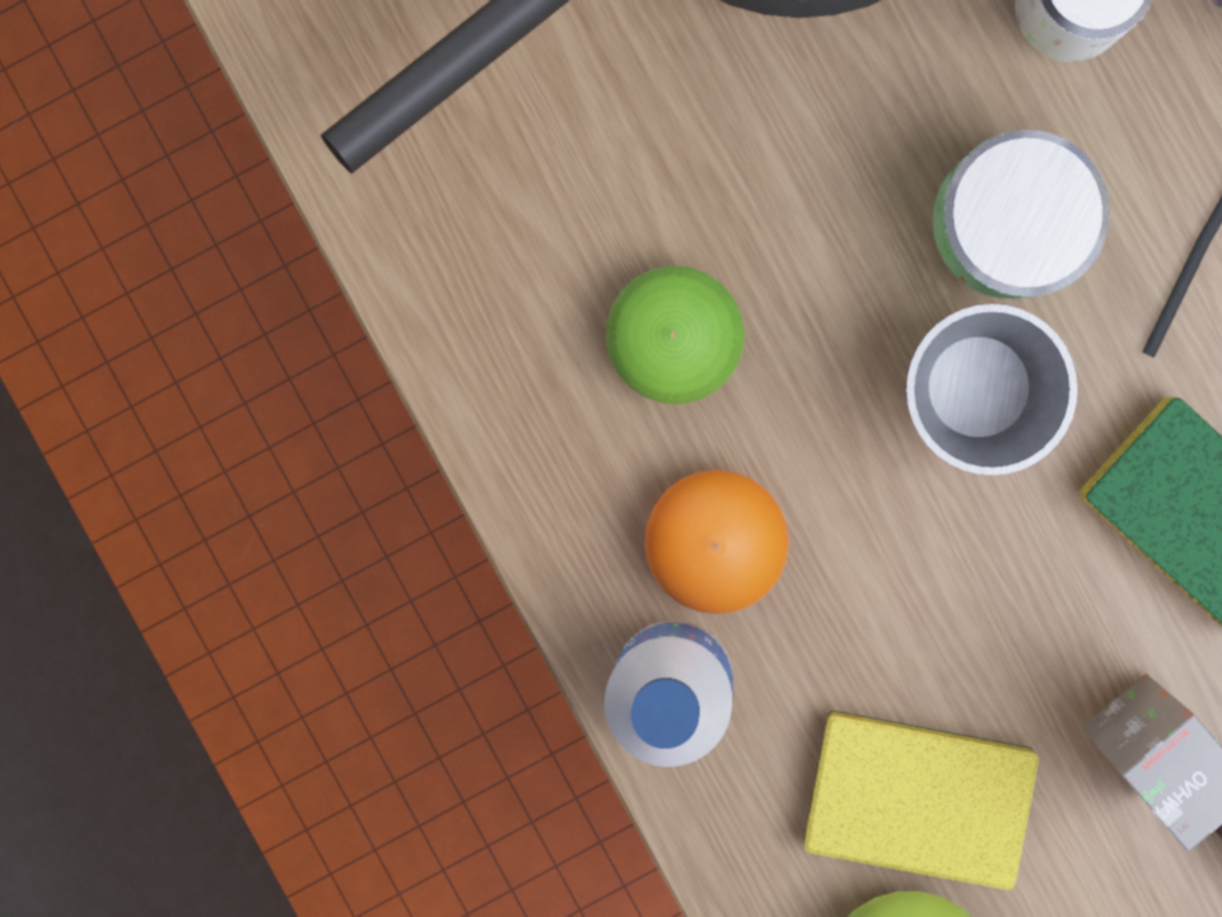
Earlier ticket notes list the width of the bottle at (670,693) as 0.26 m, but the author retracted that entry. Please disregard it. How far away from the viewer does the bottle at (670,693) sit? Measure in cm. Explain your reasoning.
Actual size ≈ 5.6 cm
Opposite edges: (606, 693), (732, 693)
Size in the image = 732 − 606 = 126 px
Focal length ≈ 3450 px
Distance from the camera = focal length × actual size ÷ size in the image = 3450 × 5.6 ÷ 126 = 153.3 cm
